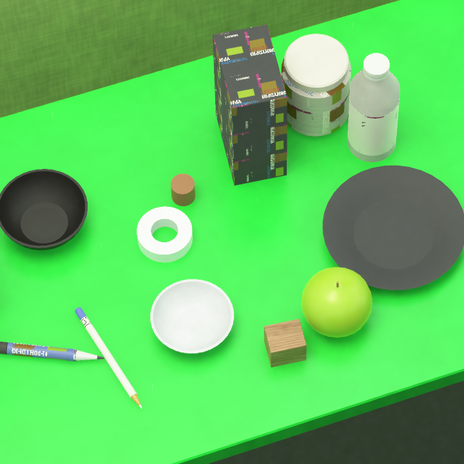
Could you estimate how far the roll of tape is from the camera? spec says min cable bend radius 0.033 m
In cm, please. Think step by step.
True span: about 6.4 cm
Endpoints: (137, 234), (192, 234)
Span in the image = 192 - 137 = 55 px
Focal length: about 2440 px
Distance = focal length * true span / span in the image = 2440 * 6.4 / 55 = 283.9 cm
